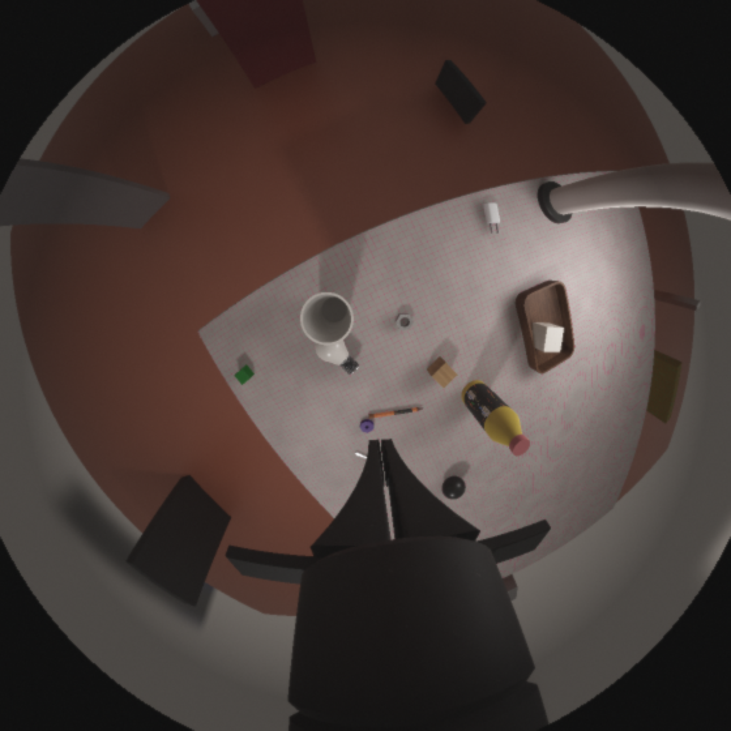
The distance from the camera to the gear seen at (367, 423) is 47 centimetres.
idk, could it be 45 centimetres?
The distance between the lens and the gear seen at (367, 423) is 47 centimetres.
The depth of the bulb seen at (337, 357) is 39 centimetres.
